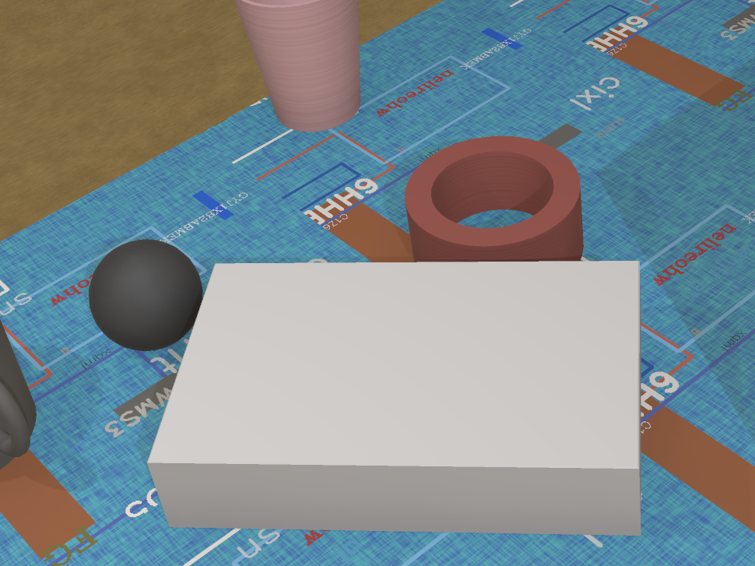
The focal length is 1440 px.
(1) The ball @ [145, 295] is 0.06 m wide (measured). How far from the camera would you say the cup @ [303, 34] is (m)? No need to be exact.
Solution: 0.9
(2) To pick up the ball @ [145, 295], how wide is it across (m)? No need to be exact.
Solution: 0.06
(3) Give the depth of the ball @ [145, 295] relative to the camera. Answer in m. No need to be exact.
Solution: 0.77
